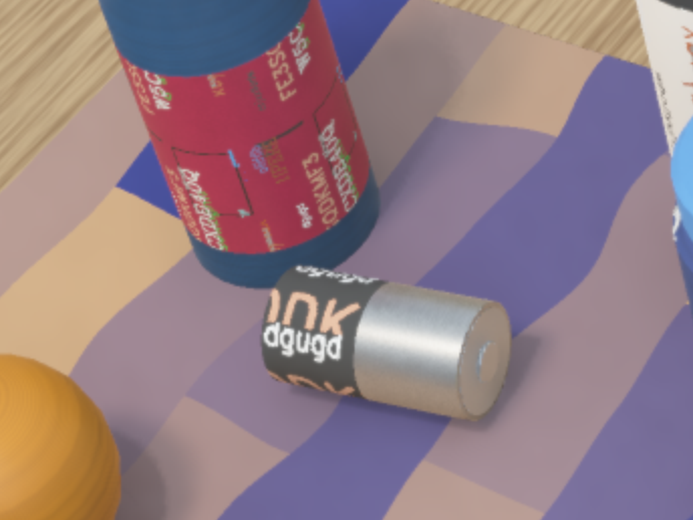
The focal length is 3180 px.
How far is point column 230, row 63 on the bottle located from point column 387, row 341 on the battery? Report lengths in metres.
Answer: roughly 0.087 m
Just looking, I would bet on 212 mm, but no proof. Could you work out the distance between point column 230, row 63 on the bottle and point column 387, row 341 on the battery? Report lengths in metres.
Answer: roughly 0.087 m
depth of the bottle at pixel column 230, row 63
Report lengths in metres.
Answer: roughly 0.863 m
